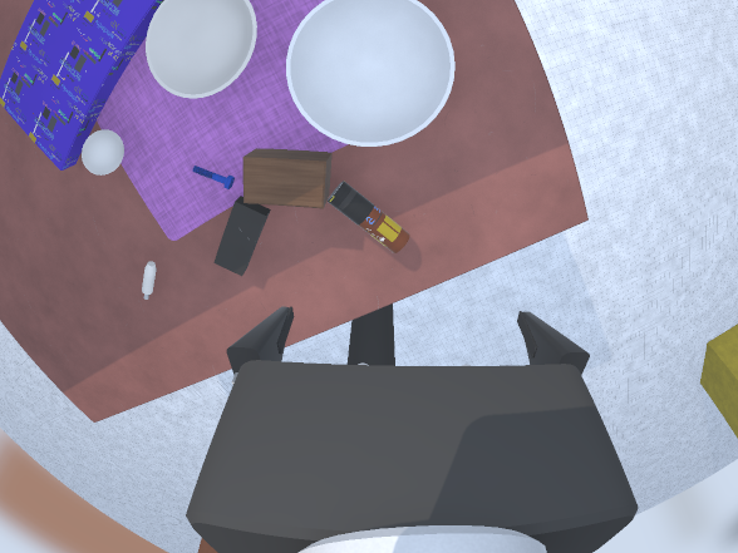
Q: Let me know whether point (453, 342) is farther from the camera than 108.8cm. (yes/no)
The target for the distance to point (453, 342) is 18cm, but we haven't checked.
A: yes
